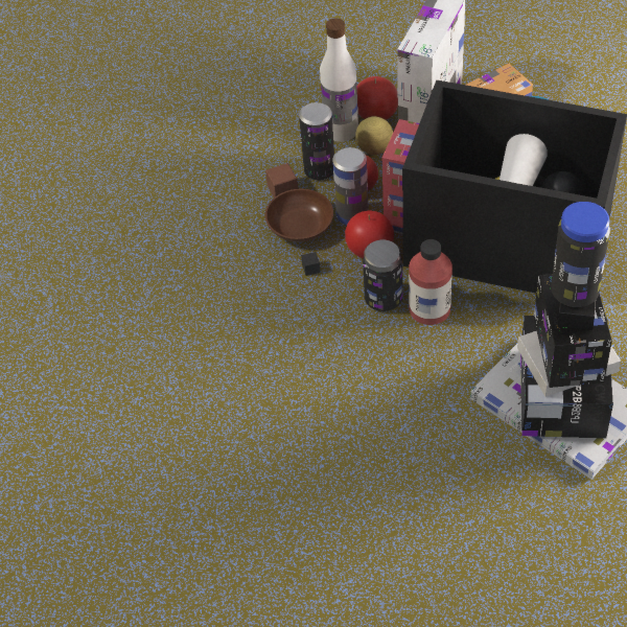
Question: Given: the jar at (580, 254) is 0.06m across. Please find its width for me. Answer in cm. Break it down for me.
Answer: Actual size ≈ 6.0 cm (from the question)
There's nothing to calculate: the width is 6.0 cm.
